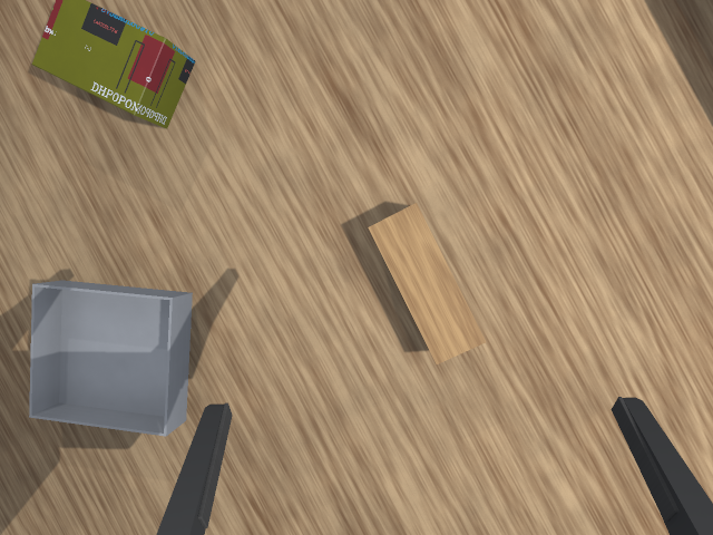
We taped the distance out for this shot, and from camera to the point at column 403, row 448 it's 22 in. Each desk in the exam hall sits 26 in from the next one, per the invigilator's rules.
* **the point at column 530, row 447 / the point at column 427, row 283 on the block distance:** 9.2 in
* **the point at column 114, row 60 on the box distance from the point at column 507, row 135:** 16.9 in
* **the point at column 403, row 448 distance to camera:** 22 in
